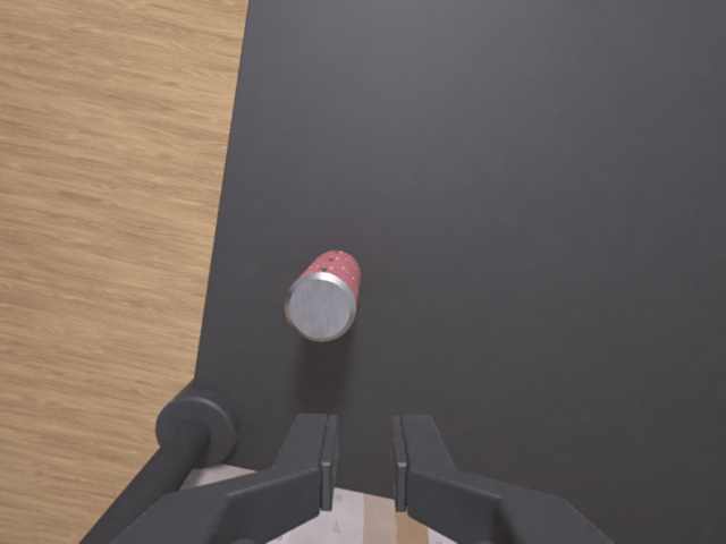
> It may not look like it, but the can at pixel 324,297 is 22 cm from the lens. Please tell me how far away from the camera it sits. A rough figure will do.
22 cm
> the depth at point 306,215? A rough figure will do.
32 cm
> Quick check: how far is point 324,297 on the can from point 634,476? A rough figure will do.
35 cm
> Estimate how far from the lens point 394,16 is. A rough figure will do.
29 cm
